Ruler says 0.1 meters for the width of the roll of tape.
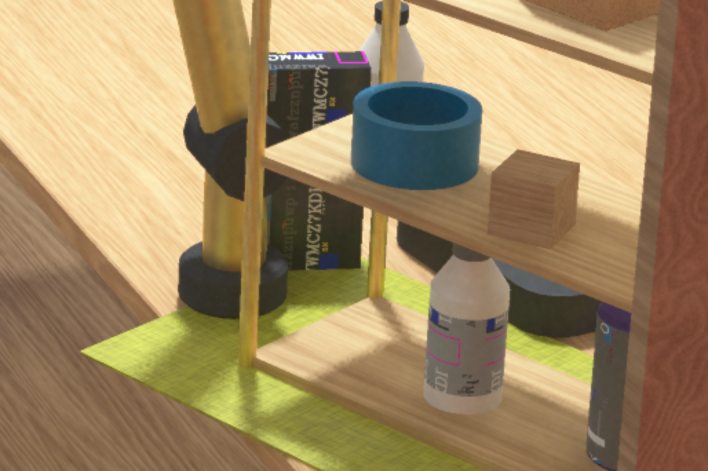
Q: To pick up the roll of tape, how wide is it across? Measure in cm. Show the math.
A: Actual span ≈ 10.0 cm, as given
There's nothing to calculate: the width is 10.0 cm.
